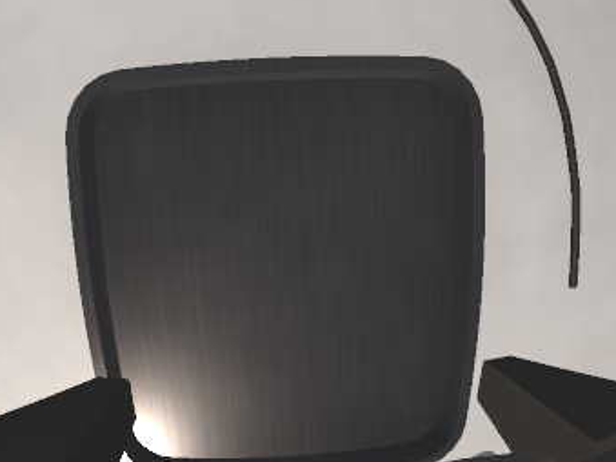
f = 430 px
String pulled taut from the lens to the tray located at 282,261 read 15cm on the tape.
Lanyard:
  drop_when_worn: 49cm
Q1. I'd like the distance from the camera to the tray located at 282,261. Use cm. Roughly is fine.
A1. Along the camera's viewing axis, the tray located at 282,261 is 15cm out.

